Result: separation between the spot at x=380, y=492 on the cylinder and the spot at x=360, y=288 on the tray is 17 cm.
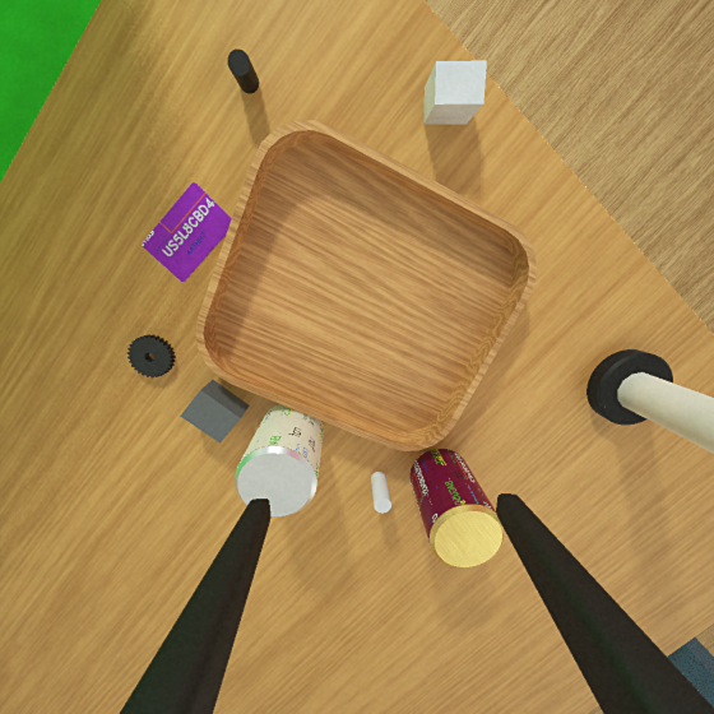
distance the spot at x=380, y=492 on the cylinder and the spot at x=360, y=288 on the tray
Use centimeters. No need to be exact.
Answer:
Straight line: 17 cm.
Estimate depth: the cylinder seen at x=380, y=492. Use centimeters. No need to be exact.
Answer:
The depth is 28 cm.
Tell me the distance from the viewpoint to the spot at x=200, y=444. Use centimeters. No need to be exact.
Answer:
Depth: 30 cm.
